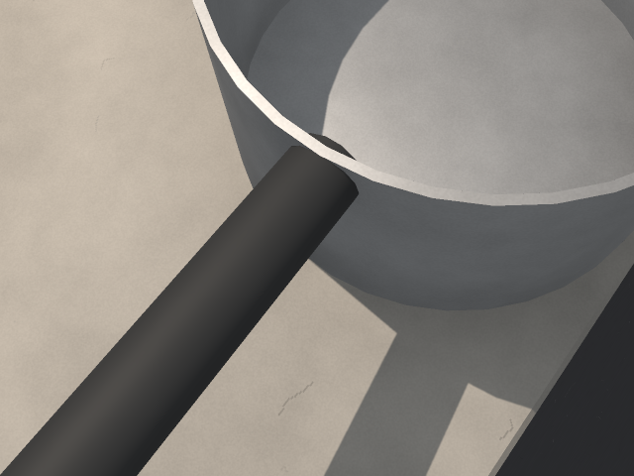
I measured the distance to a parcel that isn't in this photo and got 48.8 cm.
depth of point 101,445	15.9 cm
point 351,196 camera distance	20.3 cm
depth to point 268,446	26.5 cm
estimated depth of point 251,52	31.4 cm
